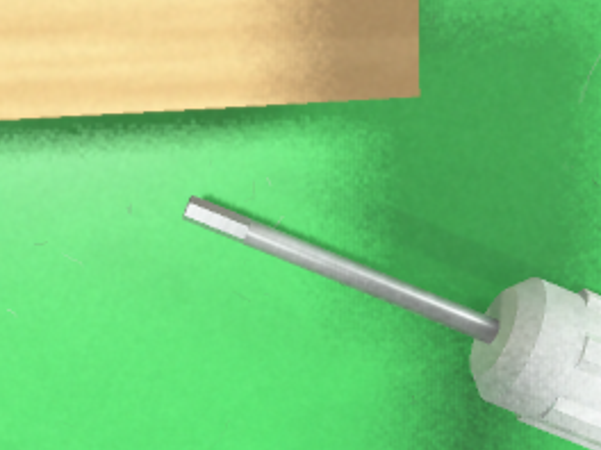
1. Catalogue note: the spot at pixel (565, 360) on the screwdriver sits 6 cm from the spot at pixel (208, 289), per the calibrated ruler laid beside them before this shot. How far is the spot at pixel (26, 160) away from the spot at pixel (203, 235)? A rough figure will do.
3 cm
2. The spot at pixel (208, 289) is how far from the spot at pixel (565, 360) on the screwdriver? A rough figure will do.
6 cm
